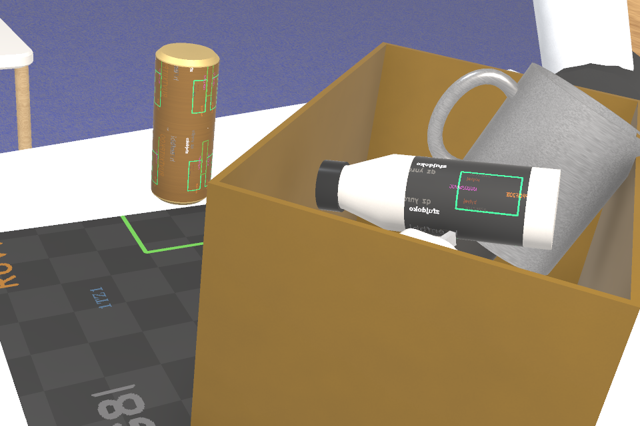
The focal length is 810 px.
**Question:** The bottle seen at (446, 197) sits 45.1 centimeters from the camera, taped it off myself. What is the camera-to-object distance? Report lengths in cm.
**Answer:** 45.1 centimeters

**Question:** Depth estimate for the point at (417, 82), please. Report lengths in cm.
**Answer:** ~65.7 centimeters

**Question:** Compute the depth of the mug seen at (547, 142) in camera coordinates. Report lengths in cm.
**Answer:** ~49.4 centimeters

